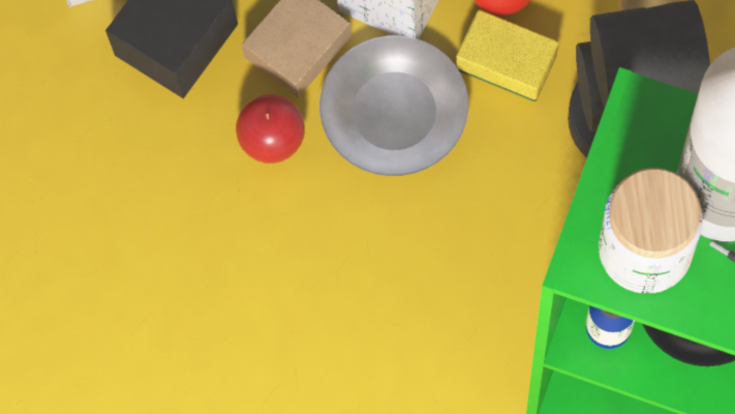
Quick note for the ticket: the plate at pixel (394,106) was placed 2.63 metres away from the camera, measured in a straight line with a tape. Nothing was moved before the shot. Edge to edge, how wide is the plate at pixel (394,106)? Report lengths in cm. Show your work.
Distance from the camera = 263.0 cm (your figure)
Edge pixels: (319, 106), (467, 106)
Size in pixels = 467 - 319 = 148 px
Focal length ~ 2400 px
Physical size = distance from the camera * size in pixels / focal length = 263.0 * 148 / 2400 = 16.2 cm
